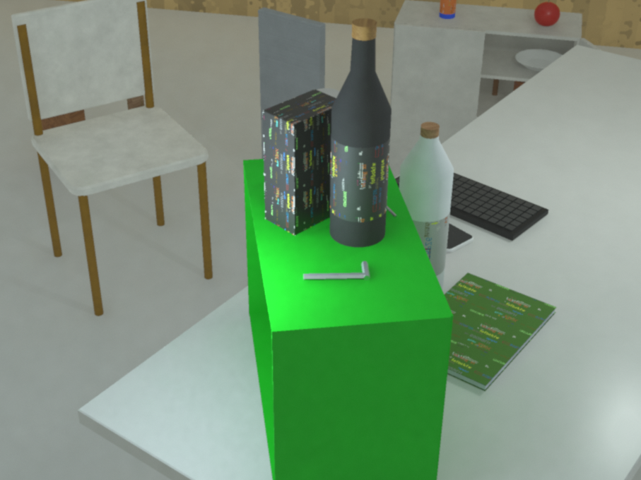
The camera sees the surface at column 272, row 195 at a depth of 1.4 meters.
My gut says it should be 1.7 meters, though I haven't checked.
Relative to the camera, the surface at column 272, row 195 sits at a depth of 1.4 meters.
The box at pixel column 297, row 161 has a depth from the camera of 1.3 meters.
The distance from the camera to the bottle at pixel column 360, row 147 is 1.2 meters.
